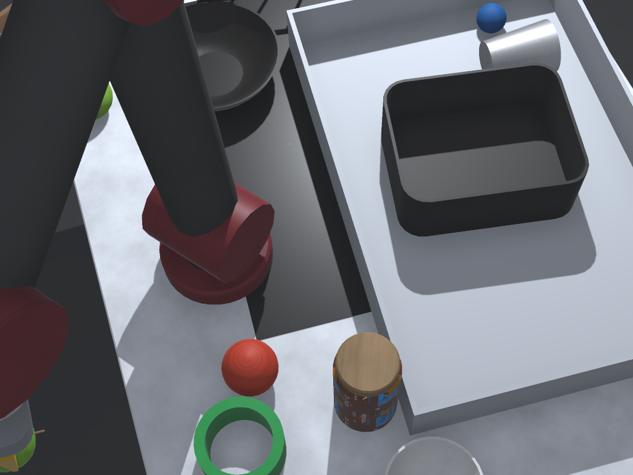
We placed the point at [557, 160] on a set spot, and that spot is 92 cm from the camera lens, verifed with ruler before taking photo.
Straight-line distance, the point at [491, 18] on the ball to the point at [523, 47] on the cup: 7 cm.
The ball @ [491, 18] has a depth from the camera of 98 cm.
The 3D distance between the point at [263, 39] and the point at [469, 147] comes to 25 cm.
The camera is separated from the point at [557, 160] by 92 cm.
